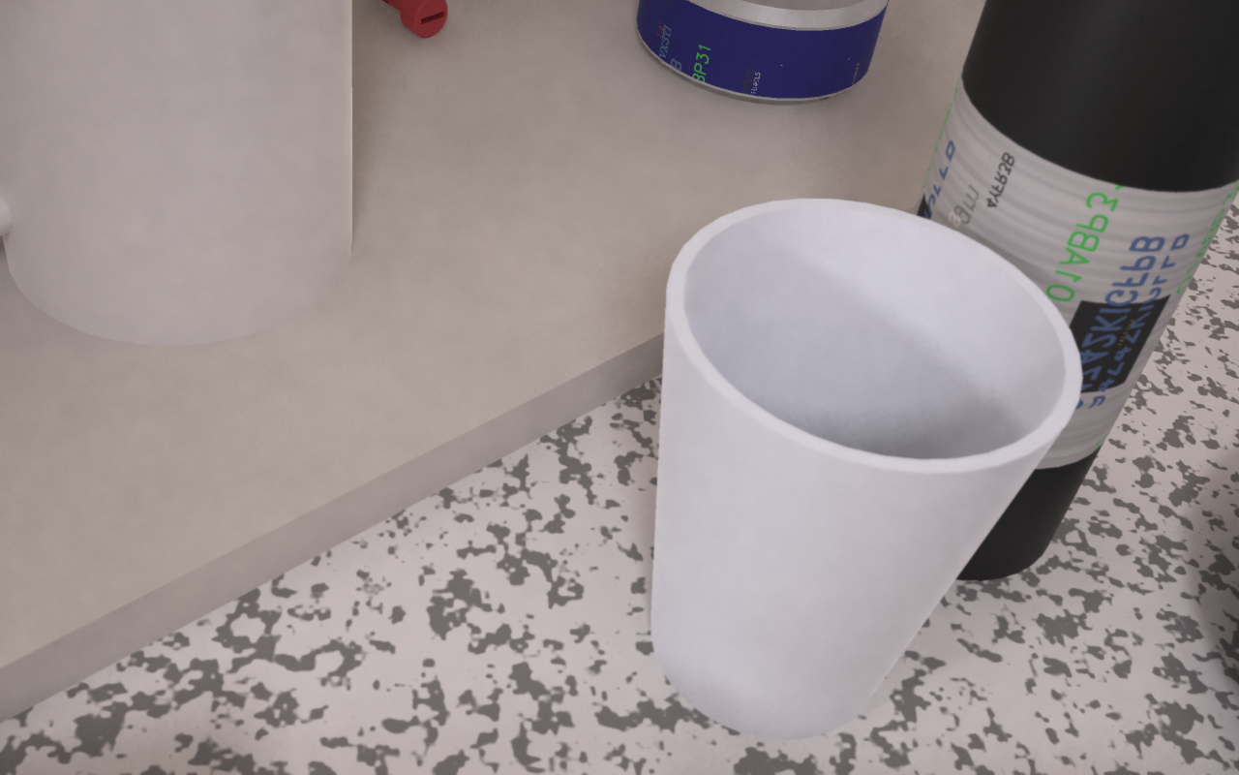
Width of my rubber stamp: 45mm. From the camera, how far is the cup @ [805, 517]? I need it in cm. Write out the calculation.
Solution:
Physical size ≈ 6.9 cm
Opposite edges: (664, 350), (965, 566)
Size in the image = √((965 - 664)² + (566 - 350)²) = 370 px
Focal length ≈ 1330 px
Distance = focal length × physical size / size in the image = 1330 × 6.9 / 370 = 24.8 cm
